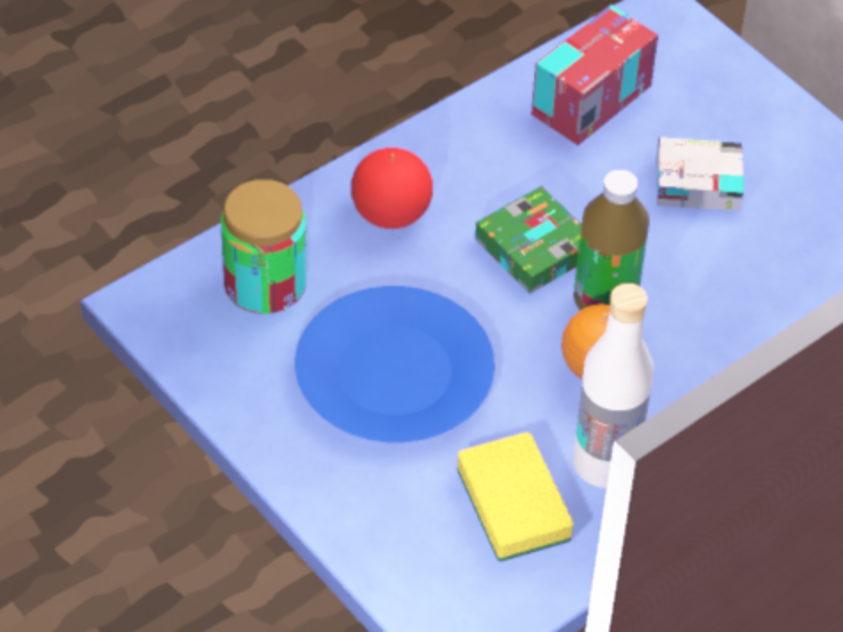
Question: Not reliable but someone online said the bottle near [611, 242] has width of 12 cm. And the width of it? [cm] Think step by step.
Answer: Depth ≈ 225.4 cm
Edge pixels: (581, 238), (645, 245)
Size in pixels = √((645 − 581)² + (245 − 238)²) = 64 px
Focal length ≈ 2450 px
Physical size = depth × size in pixels / focal length = 225.4 × 64 / 2450 = 5.9 cm
